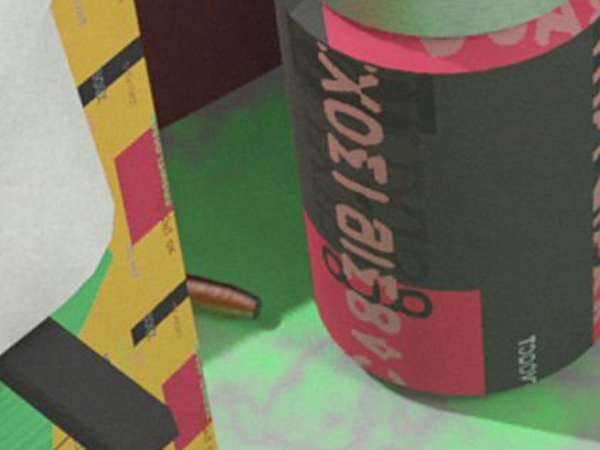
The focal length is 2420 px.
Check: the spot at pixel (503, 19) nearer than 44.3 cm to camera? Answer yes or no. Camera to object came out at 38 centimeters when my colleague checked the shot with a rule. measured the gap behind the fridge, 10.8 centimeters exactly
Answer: yes
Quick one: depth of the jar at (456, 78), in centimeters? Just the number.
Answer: 38.5
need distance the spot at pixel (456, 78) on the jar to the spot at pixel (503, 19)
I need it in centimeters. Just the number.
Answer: 1.2
